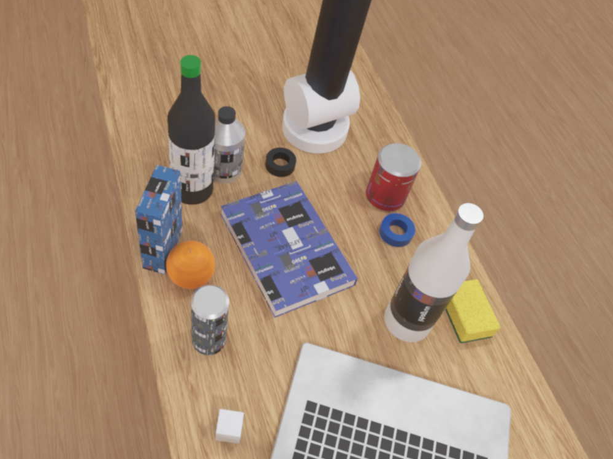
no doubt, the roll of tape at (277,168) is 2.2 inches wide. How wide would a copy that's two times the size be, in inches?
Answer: 4.4
